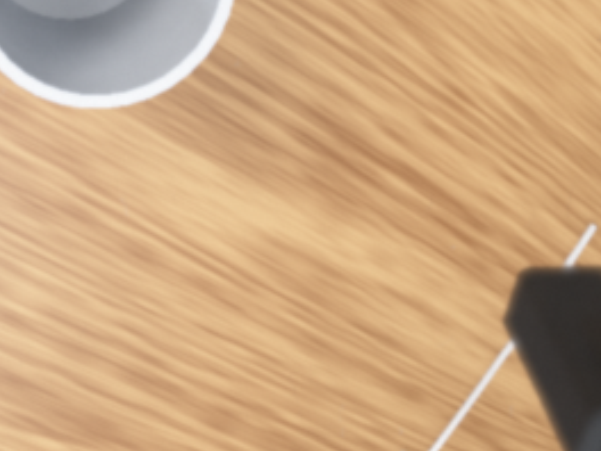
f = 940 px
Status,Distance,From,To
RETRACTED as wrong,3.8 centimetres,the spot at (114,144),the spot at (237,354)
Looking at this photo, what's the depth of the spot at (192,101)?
33.4 centimetres
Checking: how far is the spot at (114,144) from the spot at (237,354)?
10.7 centimetres
